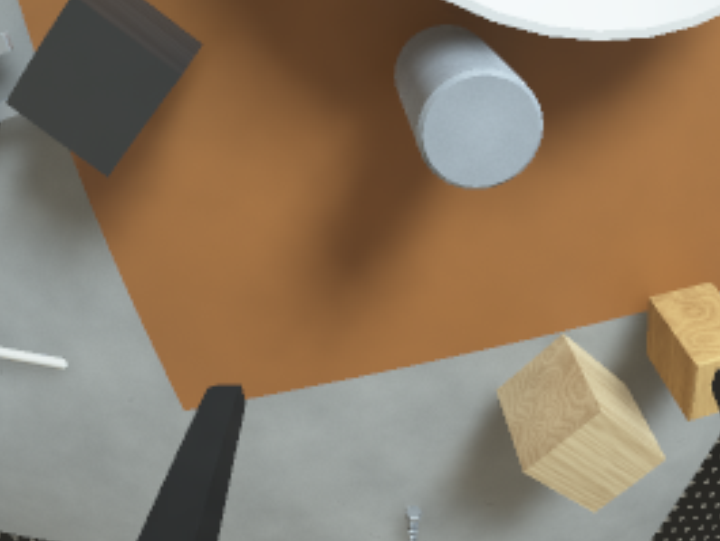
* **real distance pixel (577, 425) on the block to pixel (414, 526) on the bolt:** 131 mm
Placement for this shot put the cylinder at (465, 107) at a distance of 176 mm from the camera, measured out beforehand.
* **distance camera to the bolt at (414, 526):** 350 mm
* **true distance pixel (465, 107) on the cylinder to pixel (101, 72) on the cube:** 103 mm
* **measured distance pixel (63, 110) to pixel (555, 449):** 216 mm
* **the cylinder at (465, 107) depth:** 176 mm
